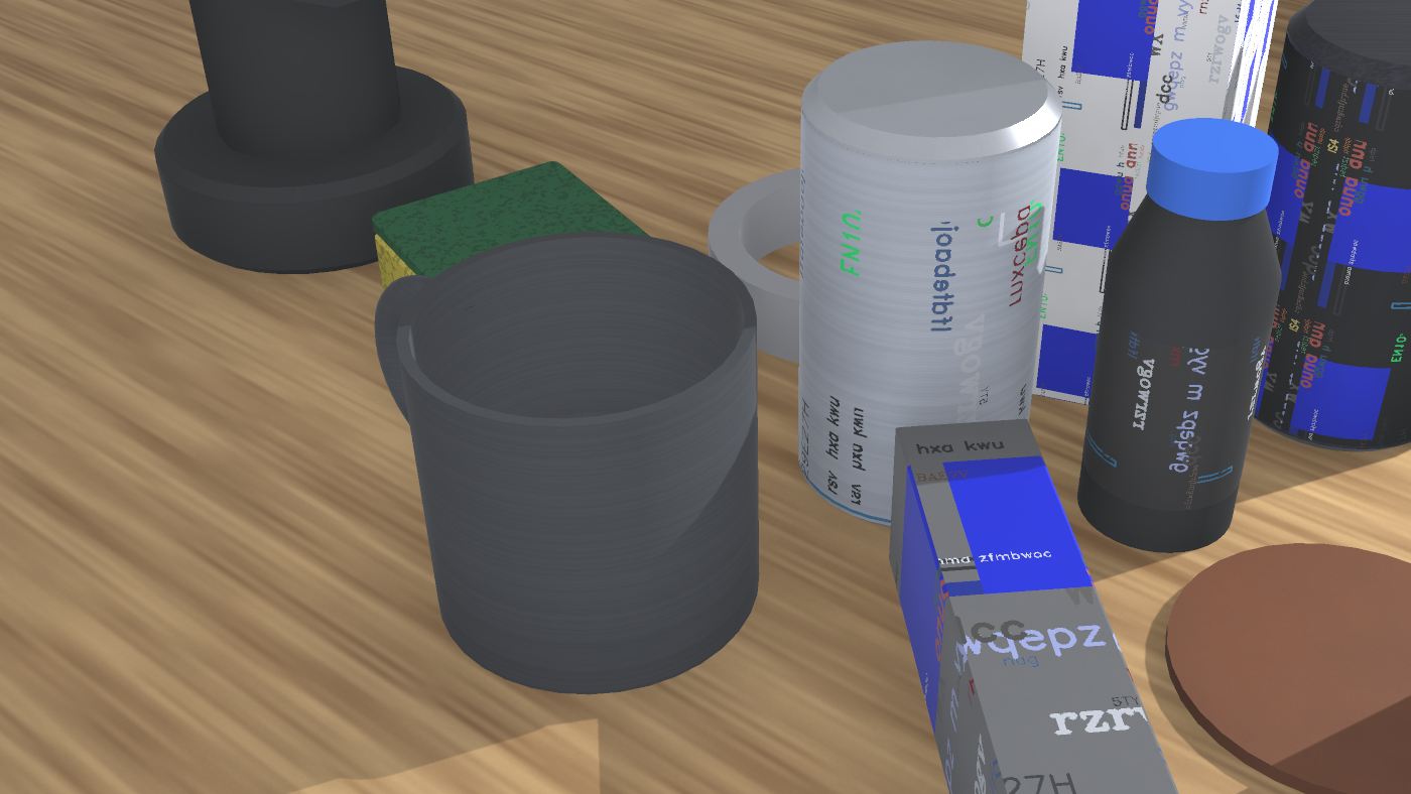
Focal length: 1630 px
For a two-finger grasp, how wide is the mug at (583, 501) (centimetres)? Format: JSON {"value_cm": 8.4}
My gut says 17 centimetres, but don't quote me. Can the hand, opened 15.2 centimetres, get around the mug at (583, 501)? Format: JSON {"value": true}
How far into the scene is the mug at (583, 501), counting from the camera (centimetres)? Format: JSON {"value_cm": 37.6}
